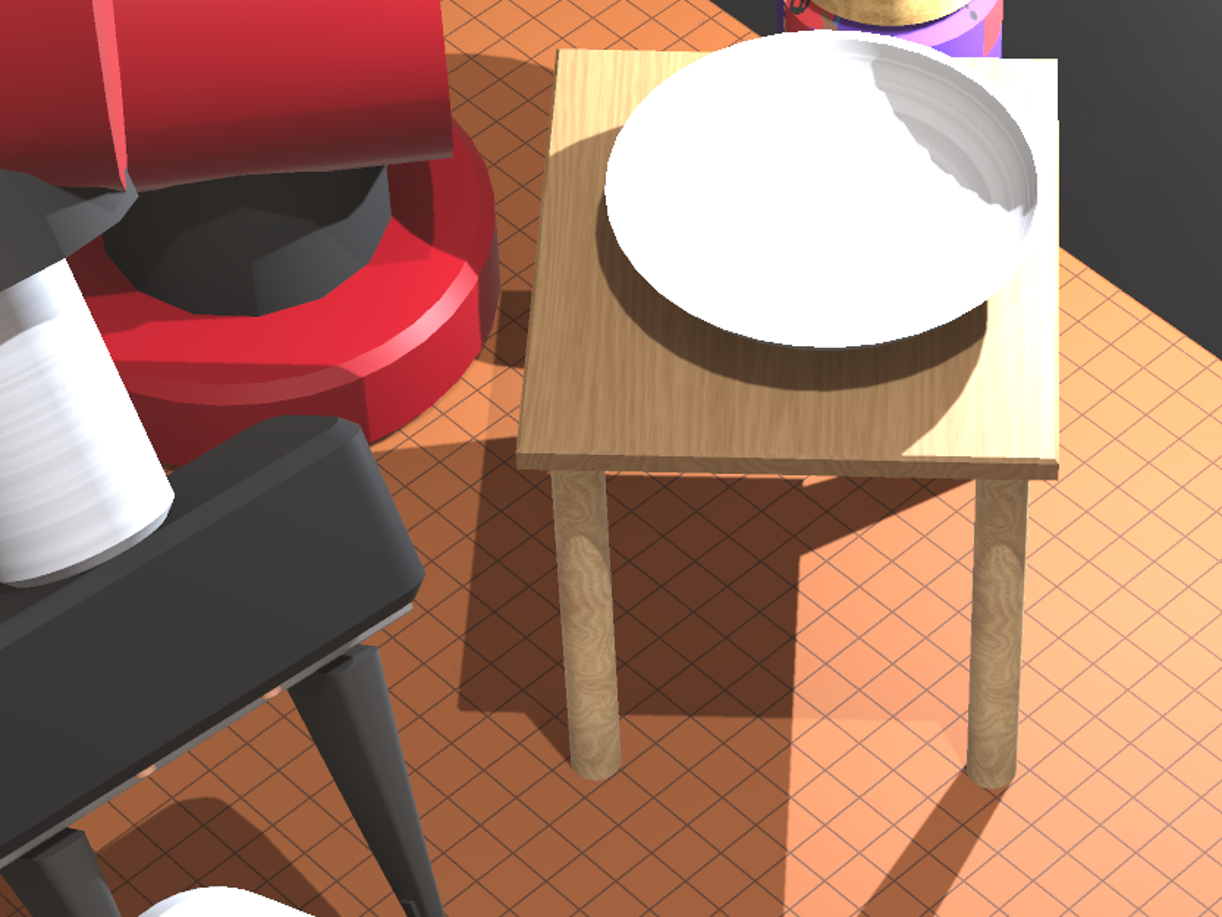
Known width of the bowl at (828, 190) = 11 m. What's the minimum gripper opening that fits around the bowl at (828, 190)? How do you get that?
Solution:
11 m can't be right, so I'll go by the picture.
Distance: about 115.3 cm
Edges: (605, 190), (1049, 190)
Size in the image = 1049 - 605 = 444 px
Focal length: about 4700 px
Real size = distance * size in the image / focal length = 115.3 * 444 / 4700 = 10.9 cm
